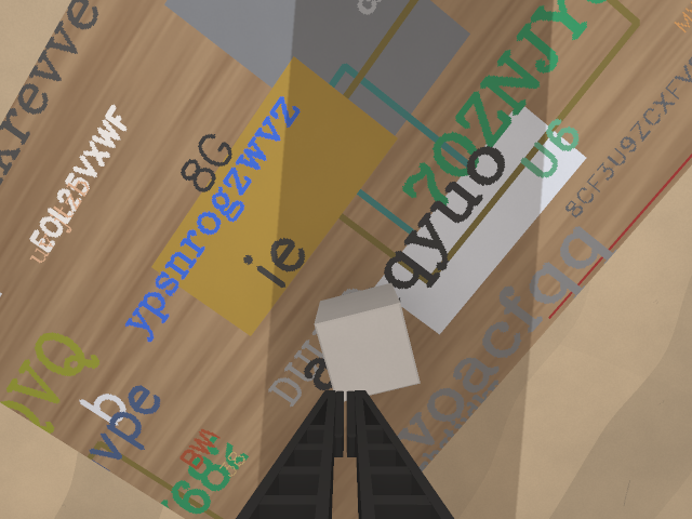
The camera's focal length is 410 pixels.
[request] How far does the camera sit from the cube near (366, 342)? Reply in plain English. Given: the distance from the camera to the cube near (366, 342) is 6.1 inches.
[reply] The distance from the camera to the cube near (366, 342) is 6.1 inches.
